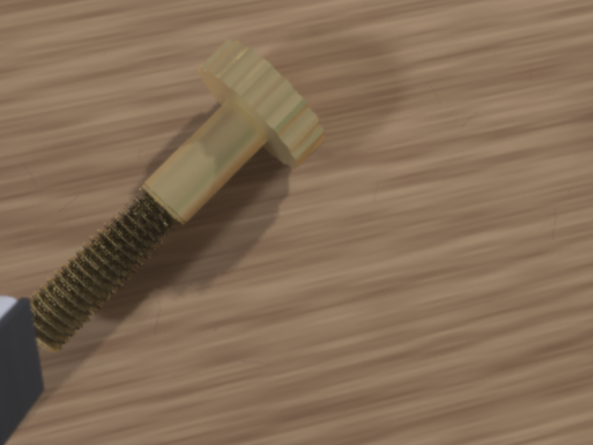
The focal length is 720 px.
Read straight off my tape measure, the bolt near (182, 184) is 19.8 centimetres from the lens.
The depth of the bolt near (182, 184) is 19.8 centimetres.
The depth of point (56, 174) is 22.5 centimetres.
